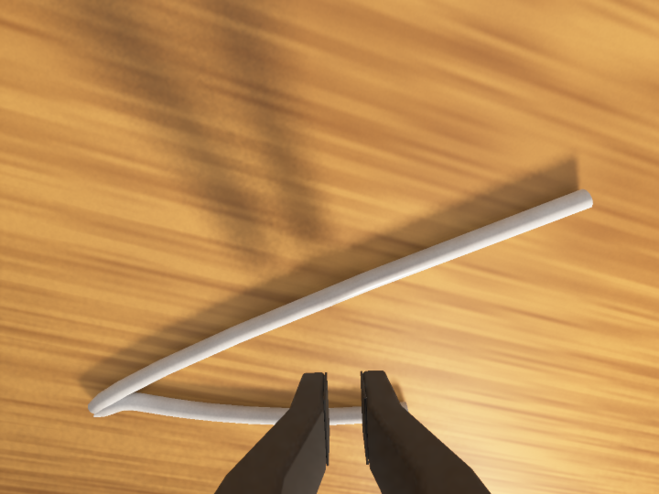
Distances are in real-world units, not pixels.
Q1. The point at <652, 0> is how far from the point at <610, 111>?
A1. About 2.8 centimetres

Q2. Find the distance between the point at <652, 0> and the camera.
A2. About 9.7 centimetres

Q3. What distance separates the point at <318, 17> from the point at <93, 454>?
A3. About 19.5 centimetres

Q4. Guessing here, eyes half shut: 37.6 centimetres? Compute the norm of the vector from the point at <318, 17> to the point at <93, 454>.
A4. About 19.5 centimetres

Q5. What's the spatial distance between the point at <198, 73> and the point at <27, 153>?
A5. About 5.7 centimetres

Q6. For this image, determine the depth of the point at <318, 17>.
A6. About 9.5 centimetres

